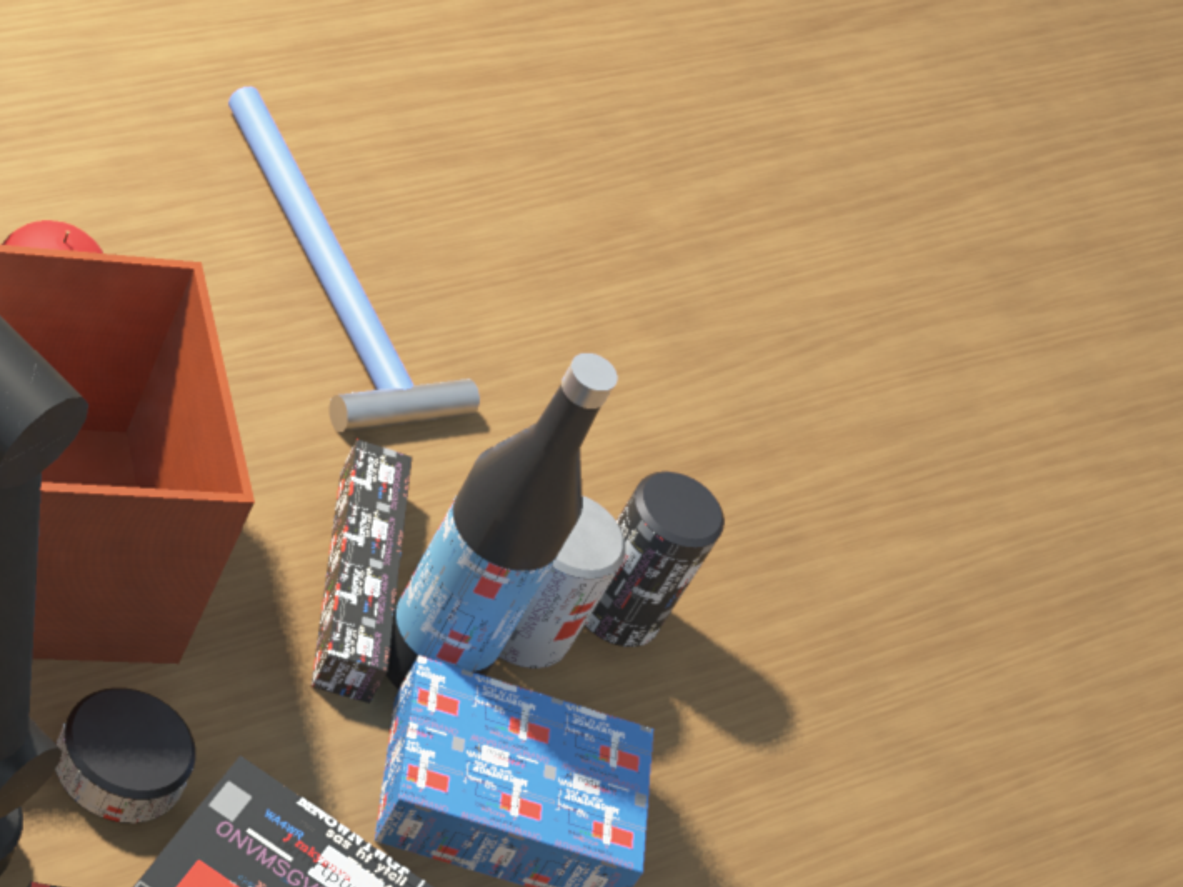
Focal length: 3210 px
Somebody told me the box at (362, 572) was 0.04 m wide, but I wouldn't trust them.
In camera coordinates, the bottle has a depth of 2.03 m.
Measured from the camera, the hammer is 2.34 m away.
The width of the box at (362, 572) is 0.05 m.
